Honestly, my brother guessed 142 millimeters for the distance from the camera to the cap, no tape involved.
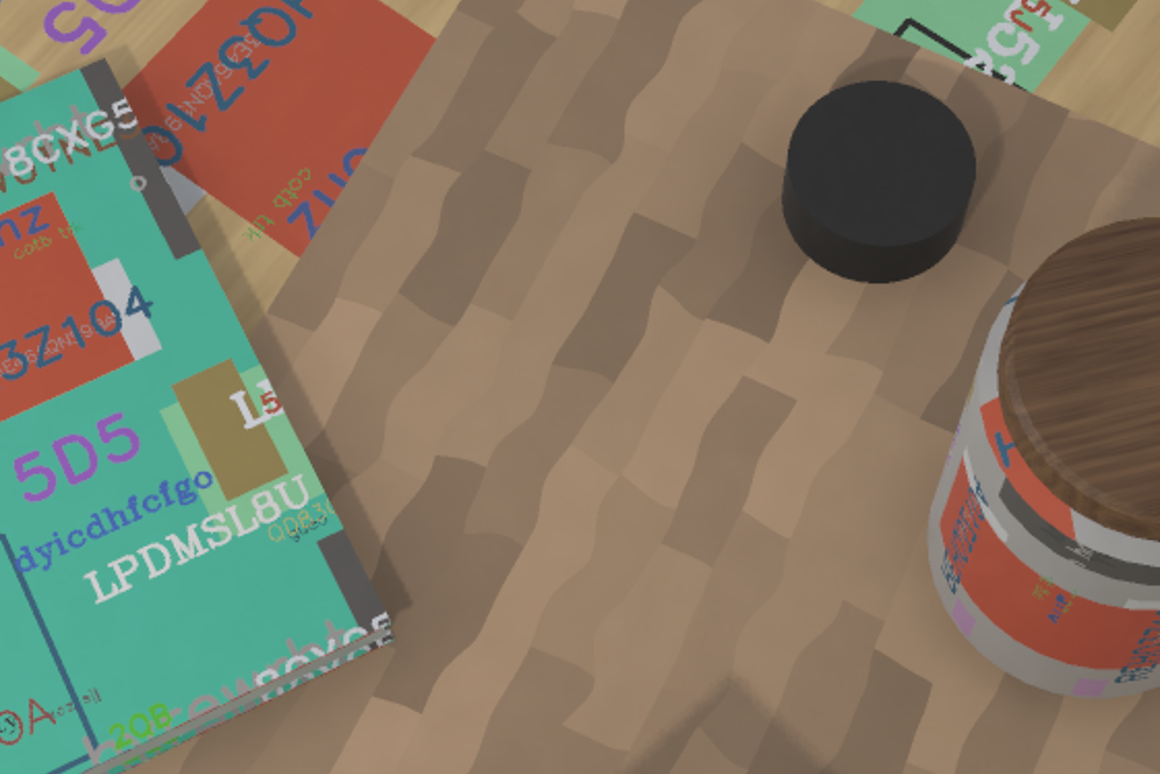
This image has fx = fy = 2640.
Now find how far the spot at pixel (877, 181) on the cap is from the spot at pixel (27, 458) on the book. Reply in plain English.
The vector from the spot at pixel (27, 458) on the book to the spot at pixel (877, 181) on the cap has a length of 253 millimeters.

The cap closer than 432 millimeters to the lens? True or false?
false

